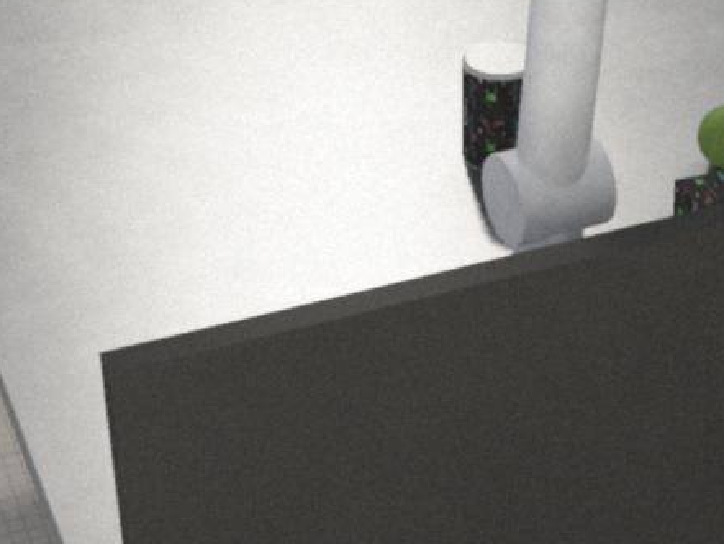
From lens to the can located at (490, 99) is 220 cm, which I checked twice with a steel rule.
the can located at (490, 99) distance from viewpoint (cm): 220
